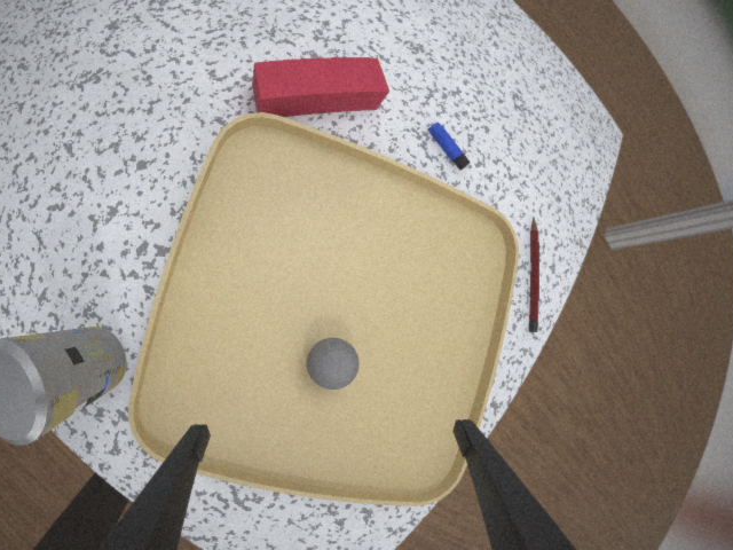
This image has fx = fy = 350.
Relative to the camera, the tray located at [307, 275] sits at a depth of 0.276 metres.
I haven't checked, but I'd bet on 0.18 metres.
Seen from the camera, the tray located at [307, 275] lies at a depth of 0.276 metres.
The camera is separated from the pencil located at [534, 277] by 0.356 metres.
